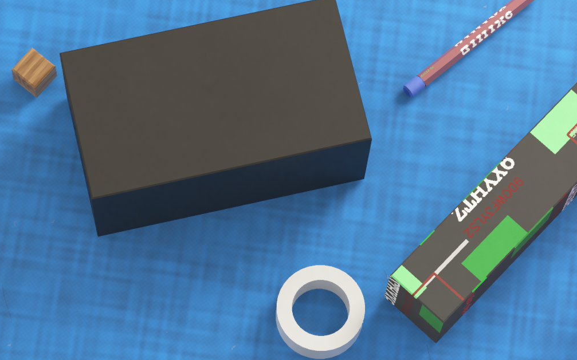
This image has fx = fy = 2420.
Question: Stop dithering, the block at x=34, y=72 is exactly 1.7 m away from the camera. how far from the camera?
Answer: 1.7 m

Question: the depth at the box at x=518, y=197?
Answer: Roughly 1.64 m

